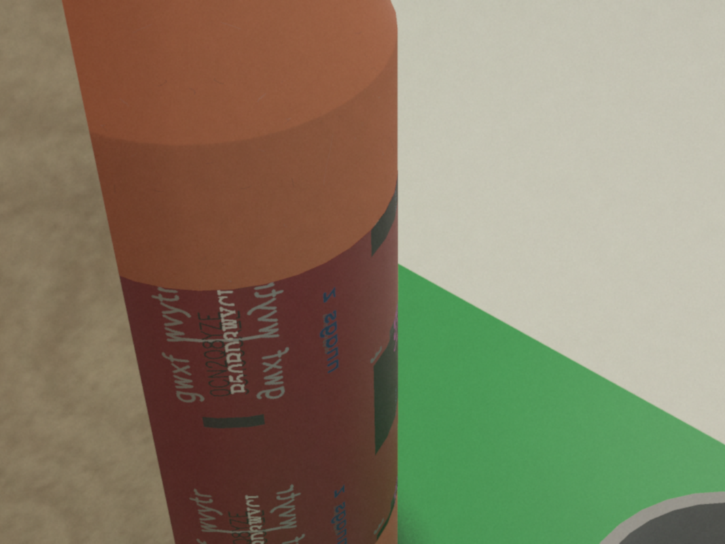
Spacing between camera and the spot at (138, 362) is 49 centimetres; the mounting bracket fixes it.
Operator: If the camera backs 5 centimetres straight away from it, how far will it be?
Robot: It works out to 54 centimetres.
